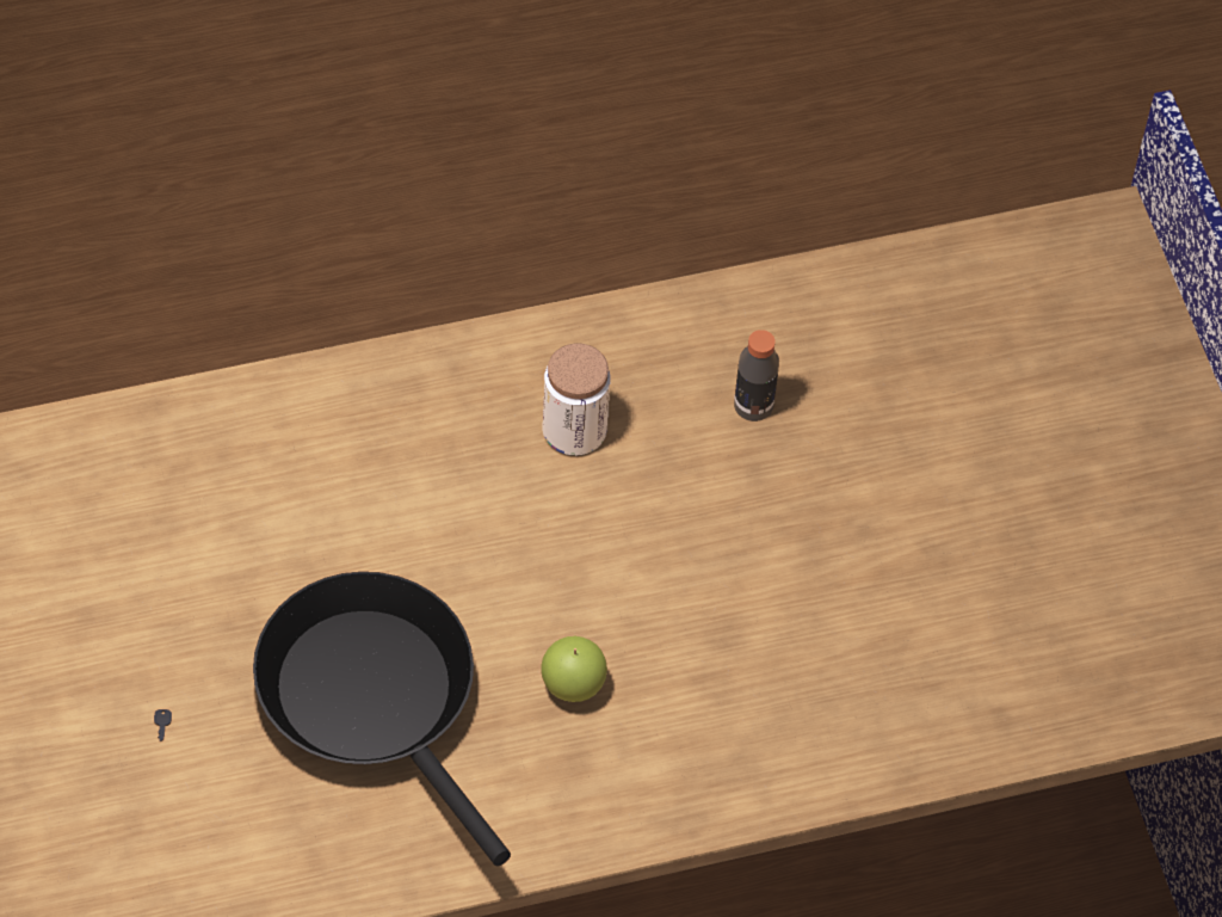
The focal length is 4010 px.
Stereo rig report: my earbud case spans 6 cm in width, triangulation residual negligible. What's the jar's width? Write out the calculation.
Distance from the camera ≈ 448.5 cm
Edge pixels: (545, 397), (608, 400)
Apparent span = √((608 − 545)² + (400 − 397)²) = 63 px
Real span = distance from the camera × apparent span ÷ focal length = 448.5 × 63 ÷ 4010 = 7.0 cm
